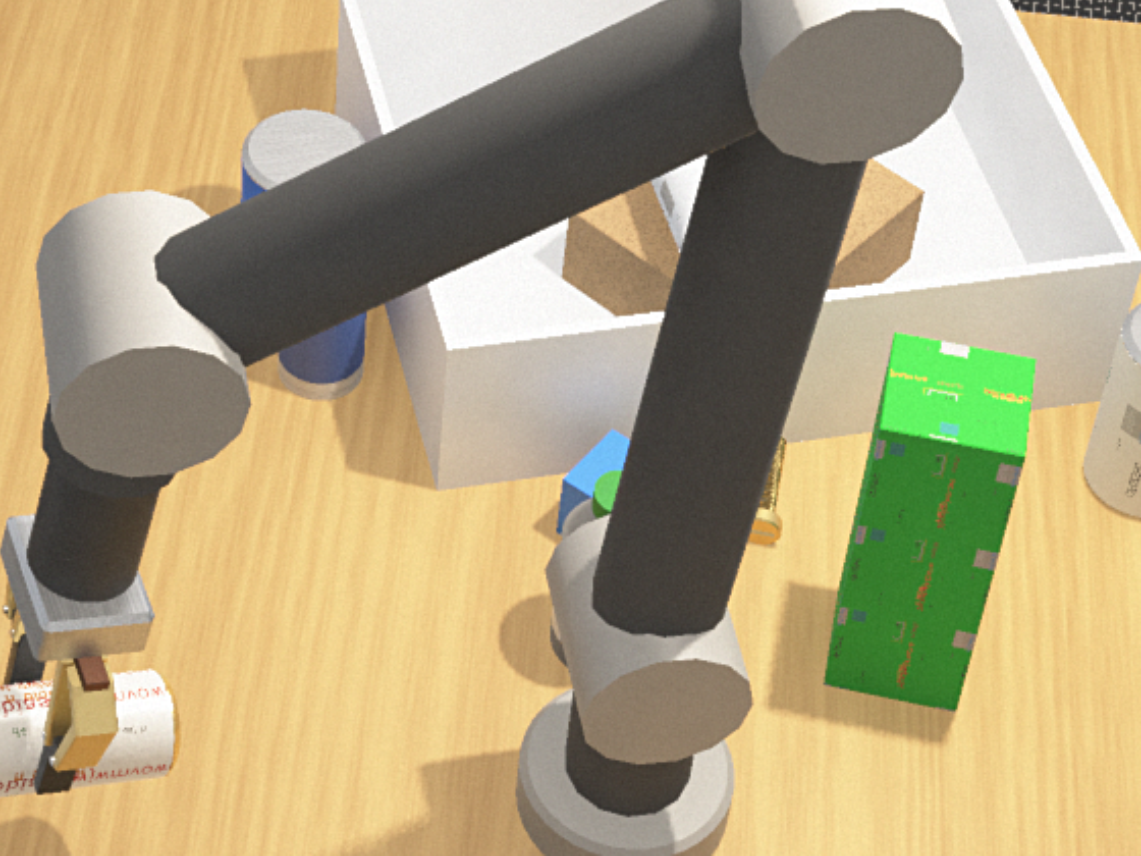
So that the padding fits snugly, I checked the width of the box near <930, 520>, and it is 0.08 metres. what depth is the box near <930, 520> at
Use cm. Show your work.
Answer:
Physical span = 8.0 cm (as stated)
Opposite edges: (856, 506), (1003, 538)
Apparent span = √((1003 − 856)² + (538 − 506)²) = 150 px
Focal length ≈ 3190 px
Distance from the camera = focal length × physical span ÷ apparent span = 3190 × 8.0 ÷ 150 = 170.1 cm
